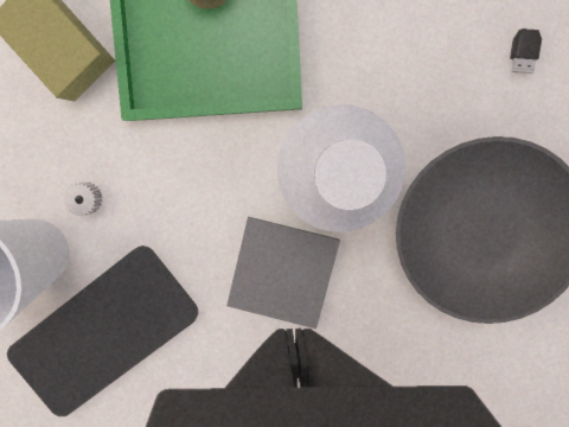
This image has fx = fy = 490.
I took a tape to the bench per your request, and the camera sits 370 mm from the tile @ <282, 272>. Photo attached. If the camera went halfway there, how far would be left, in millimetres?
185 mm.

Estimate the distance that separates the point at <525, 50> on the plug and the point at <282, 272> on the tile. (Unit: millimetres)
226 mm.

